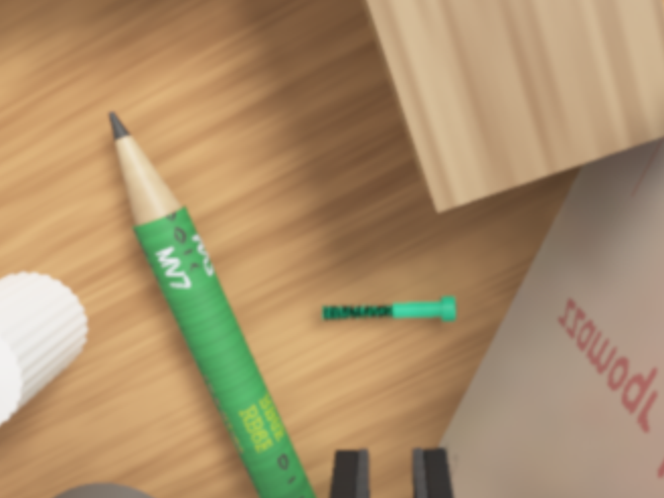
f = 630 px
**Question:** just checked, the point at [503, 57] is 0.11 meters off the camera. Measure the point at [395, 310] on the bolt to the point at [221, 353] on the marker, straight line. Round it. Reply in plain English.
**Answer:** Measured point to point, the point at [395, 310] on the bolt and the point at [221, 353] on the marker are 0.05 meters apart.

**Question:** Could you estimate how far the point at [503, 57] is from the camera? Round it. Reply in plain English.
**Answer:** The z-distance from the camera to the point at [503, 57] is 0.11 meters.

